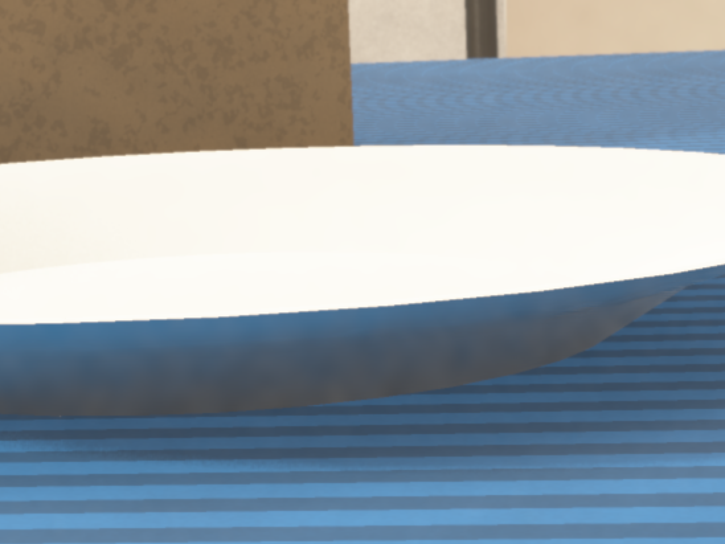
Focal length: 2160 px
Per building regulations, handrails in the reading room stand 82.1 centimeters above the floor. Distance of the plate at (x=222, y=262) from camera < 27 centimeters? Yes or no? No.
